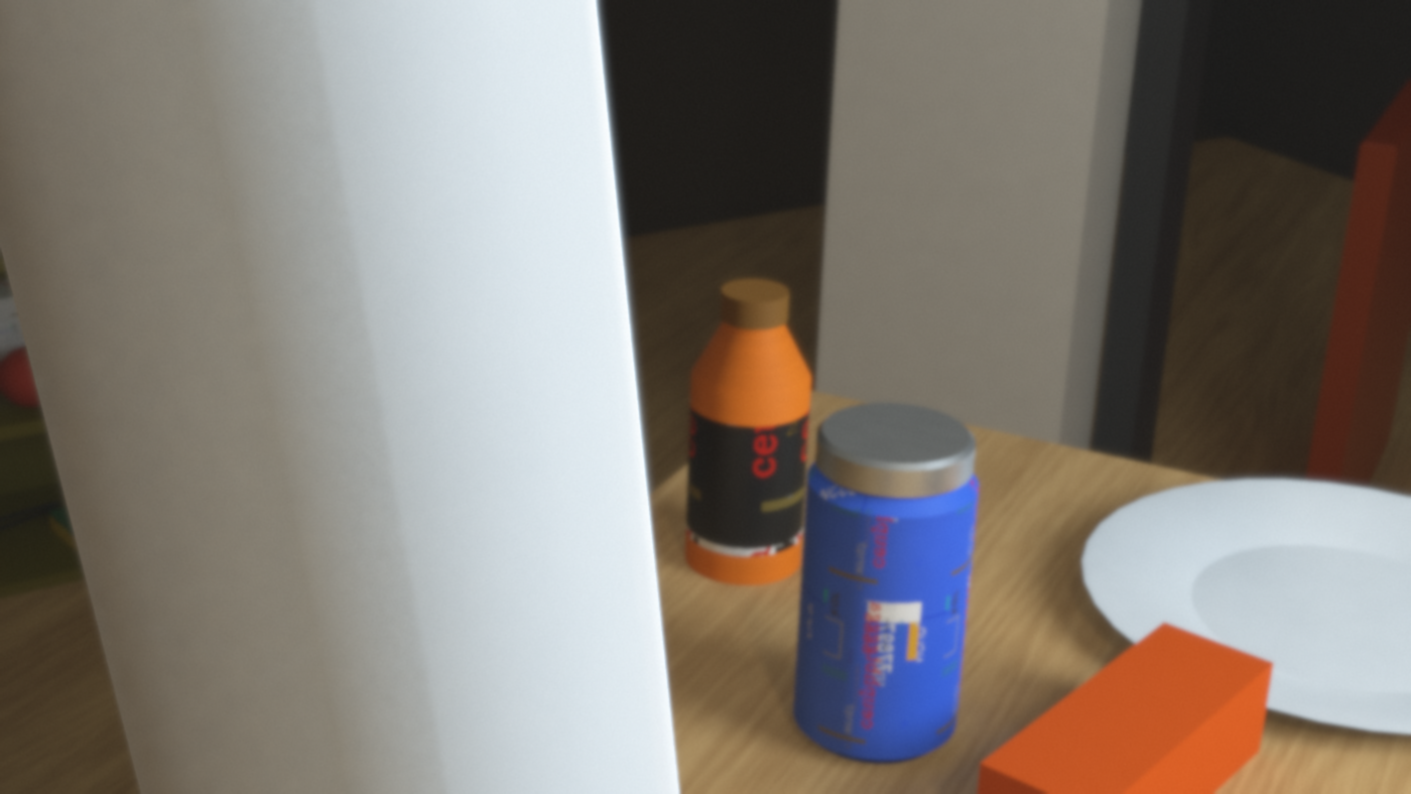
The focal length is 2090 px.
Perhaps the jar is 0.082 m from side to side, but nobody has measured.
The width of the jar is 0.063 m.
